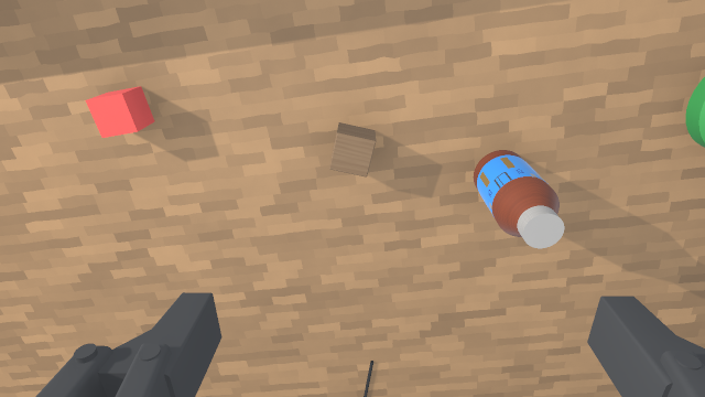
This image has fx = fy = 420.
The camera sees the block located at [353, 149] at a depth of 0.37 m.
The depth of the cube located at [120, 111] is 0.36 m.
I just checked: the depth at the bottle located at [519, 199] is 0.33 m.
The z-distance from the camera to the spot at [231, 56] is 0.37 m.
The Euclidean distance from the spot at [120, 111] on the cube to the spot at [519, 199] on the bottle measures 0.34 m.
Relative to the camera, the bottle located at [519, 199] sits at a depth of 0.33 m.
